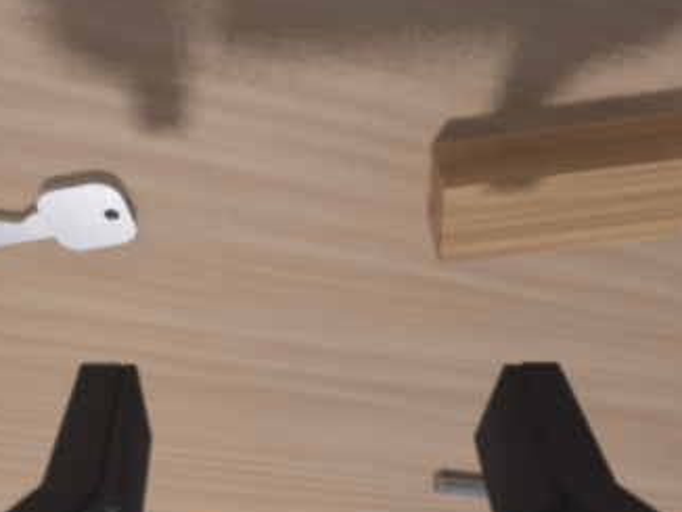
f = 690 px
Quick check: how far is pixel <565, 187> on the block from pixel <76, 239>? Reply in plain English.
Looks like 0.113 m.
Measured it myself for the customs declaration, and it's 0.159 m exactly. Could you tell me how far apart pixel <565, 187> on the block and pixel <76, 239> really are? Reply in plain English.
The stated value is 0.159 m.
